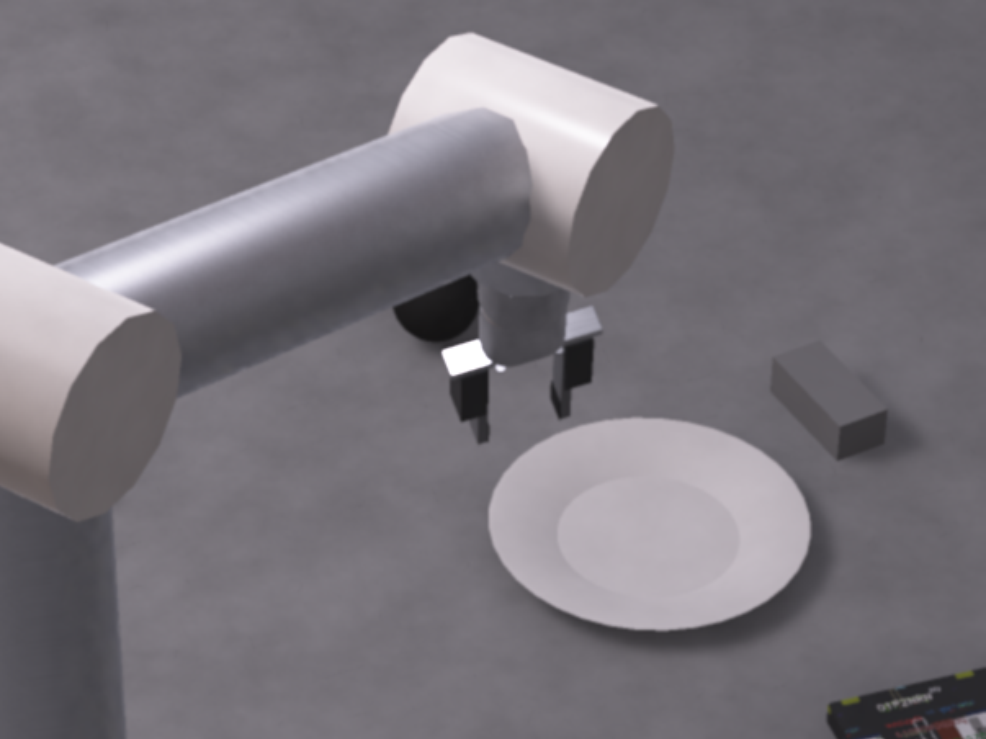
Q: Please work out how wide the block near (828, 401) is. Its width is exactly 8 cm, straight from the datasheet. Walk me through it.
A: True size = 8.0 cm (your figure)
So the width is 8.0 cm.
